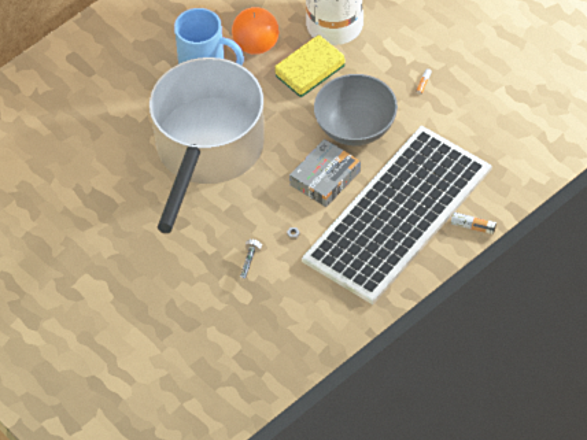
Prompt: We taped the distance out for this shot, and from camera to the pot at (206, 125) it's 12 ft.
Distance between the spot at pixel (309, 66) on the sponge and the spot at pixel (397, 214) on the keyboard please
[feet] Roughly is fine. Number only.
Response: 1

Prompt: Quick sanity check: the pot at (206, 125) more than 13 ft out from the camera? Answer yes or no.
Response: No.

